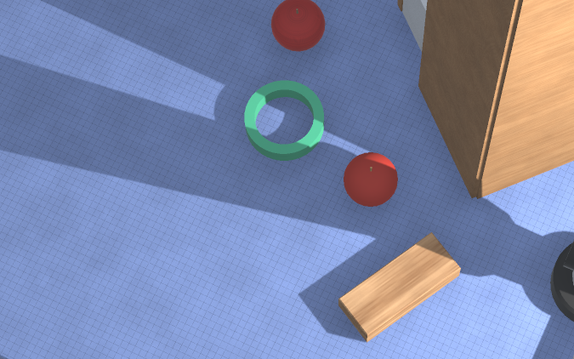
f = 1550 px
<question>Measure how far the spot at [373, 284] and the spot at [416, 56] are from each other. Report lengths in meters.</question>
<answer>0.33</answer>
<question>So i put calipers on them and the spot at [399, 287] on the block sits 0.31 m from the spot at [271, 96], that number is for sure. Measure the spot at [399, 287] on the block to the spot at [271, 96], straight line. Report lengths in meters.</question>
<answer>0.31</answer>
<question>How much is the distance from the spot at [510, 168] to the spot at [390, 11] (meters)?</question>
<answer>0.3</answer>
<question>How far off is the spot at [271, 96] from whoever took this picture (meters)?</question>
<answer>2.01</answer>
